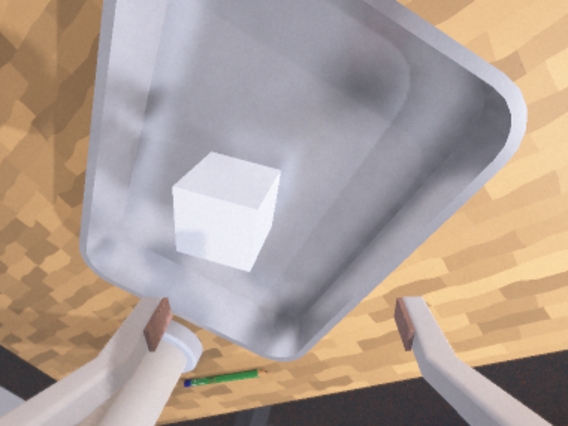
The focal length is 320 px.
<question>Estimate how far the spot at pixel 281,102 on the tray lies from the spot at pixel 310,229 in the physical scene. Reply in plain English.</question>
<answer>Looks like 0.105 meters.</answer>
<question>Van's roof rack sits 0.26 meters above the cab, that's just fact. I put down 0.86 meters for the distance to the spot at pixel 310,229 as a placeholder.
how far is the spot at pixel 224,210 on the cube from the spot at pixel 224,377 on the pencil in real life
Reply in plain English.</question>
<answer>0.321 meters</answer>
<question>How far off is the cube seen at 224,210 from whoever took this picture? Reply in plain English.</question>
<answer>It's roughly 0.202 meters from the lens.</answer>
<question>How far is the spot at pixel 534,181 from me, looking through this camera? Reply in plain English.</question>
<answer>Close to 0.198 meters.</answer>
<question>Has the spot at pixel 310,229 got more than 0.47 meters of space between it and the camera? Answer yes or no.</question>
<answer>No</answer>
